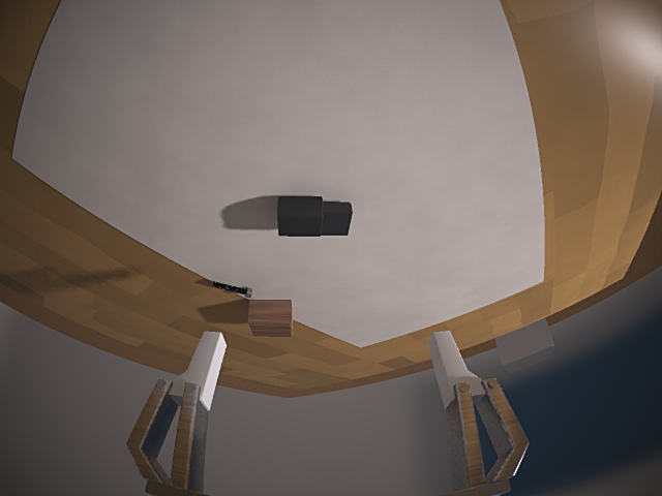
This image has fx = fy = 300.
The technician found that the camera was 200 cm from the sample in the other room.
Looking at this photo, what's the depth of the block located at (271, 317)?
27.4 cm.
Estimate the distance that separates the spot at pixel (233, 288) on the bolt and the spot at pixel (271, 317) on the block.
4.7 cm.
